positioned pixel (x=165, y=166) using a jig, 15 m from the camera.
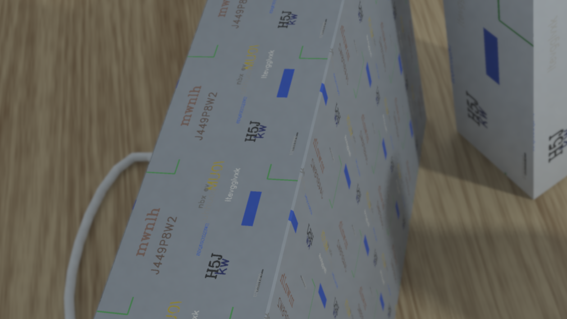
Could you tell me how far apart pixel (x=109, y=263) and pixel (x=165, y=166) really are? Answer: 0.257 m
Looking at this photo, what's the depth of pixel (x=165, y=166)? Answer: That 15 m doesn't fit this picture. I'd estimate 0.331 m.
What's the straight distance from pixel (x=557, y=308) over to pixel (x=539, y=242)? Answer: 0.042 m
